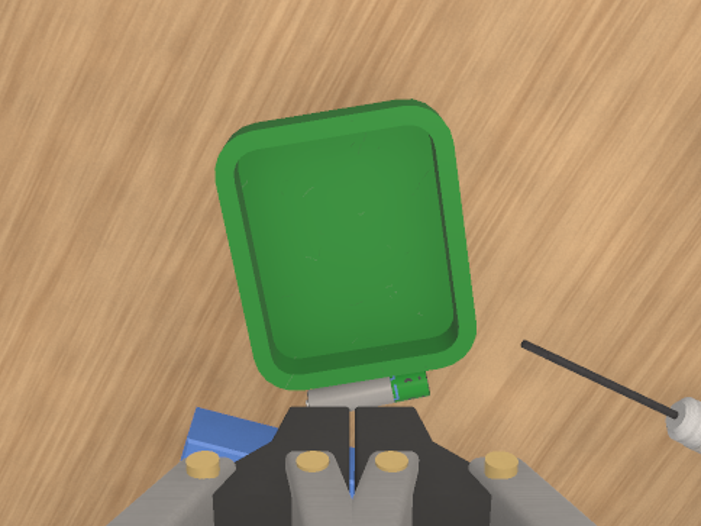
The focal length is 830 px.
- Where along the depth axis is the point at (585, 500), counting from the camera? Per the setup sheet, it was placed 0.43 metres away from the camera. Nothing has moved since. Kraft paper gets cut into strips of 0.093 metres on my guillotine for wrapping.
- 0.43 metres
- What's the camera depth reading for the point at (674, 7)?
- 0.352 metres
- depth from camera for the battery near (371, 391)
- 0.392 metres
